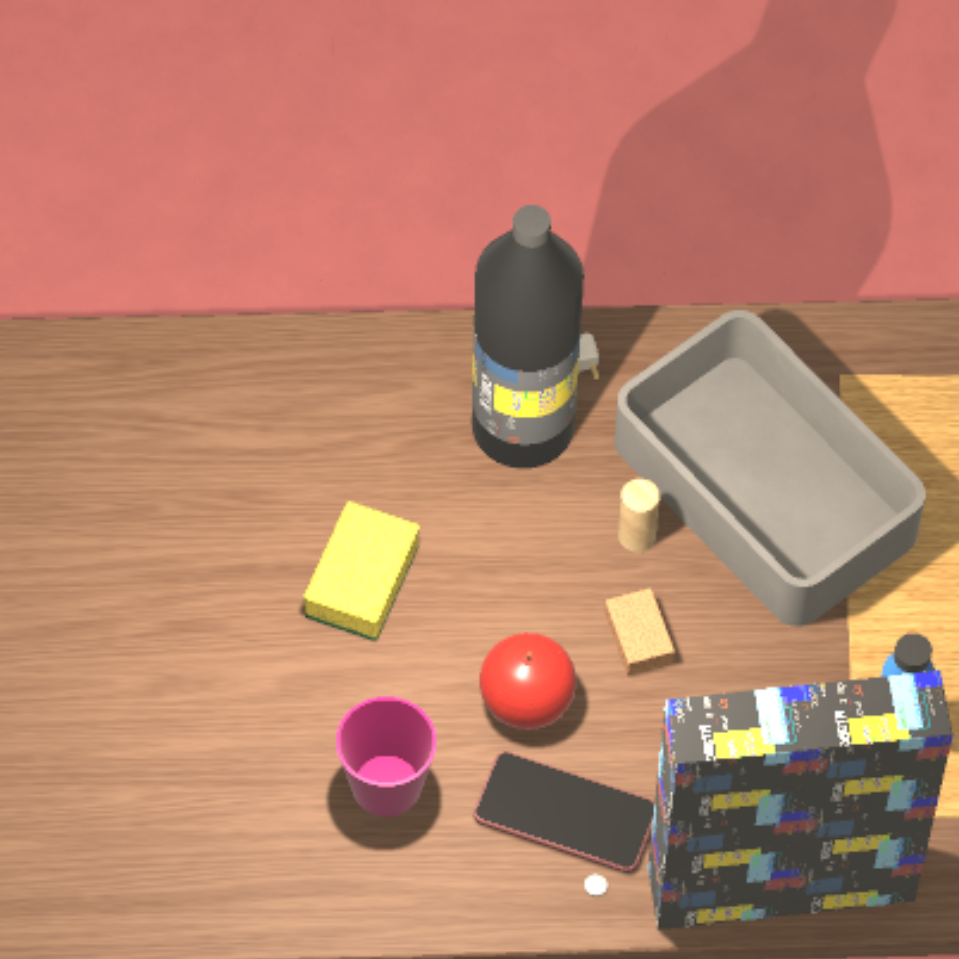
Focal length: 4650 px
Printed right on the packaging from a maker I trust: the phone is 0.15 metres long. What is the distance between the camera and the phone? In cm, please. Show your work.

Real span ≈ 15.0 cm (your figure)
Endpoints: (485, 785), (648, 839)
Span in the image = √((648 - 485)² + (839 - 785)²) = 172 px
Depth = focal length · real span / span in the image = 4650 · 15.0 / 172 = 405.5 cm
